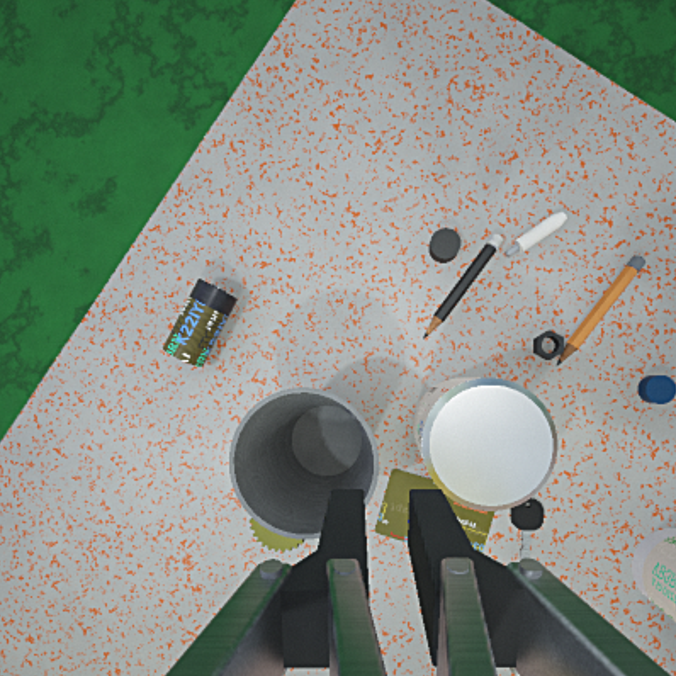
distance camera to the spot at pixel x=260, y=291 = 37.8 cm
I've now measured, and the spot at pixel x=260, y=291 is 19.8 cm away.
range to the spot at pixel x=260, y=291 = 19.8 cm
